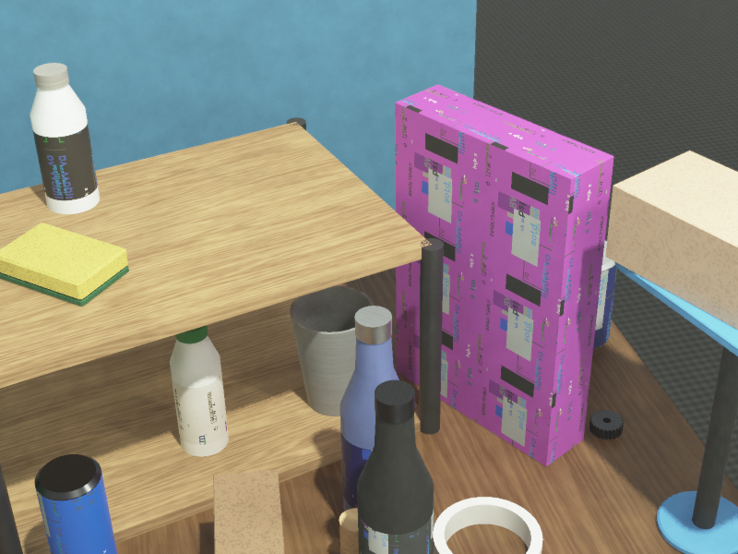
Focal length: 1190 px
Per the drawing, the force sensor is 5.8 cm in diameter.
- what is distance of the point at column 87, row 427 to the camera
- Roughly 118.8 cm from the viewpoint.
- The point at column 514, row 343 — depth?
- Maybe 111 cm.
